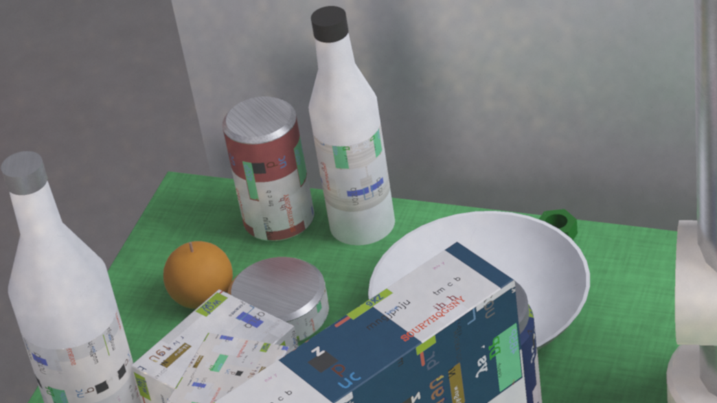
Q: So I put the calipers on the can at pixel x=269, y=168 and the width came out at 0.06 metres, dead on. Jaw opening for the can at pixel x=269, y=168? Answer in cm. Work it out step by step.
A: Physical span = 6.0 cm (your figure)
There's nothing to calculate: the width is 6.0 cm.
